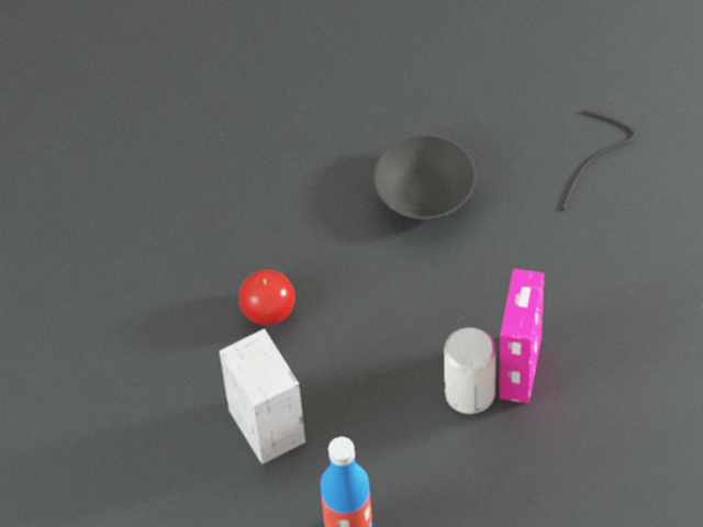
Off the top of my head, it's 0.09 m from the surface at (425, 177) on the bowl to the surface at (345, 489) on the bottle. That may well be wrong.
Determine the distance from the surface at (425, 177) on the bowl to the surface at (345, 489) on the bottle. 0.6 m
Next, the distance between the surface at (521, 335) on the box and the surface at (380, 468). 0.27 m
